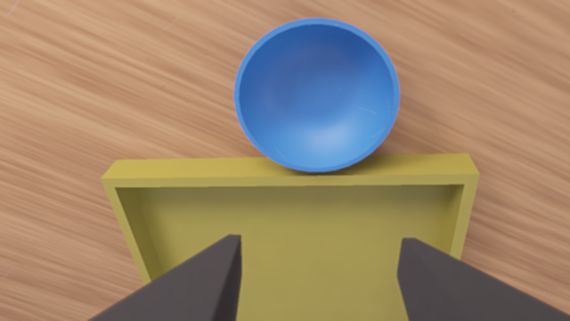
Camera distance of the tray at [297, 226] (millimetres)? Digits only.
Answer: 306
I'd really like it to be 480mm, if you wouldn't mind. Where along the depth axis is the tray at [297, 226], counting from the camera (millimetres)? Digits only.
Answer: 306
